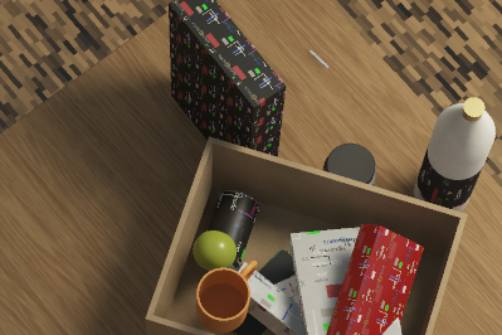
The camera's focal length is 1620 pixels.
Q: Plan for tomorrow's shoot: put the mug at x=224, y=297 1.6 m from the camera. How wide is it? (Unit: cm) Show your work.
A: Depth: about 240.9 cm
Edge pixels: (197, 288), (249, 299)
Size in pixels = sqrt((249 - 197)^2 + (299 - 288)^2) = 53 px
Real size = depth * size in pixels / focal length = 240.9 * 53 / 1620 = 7.9 cm
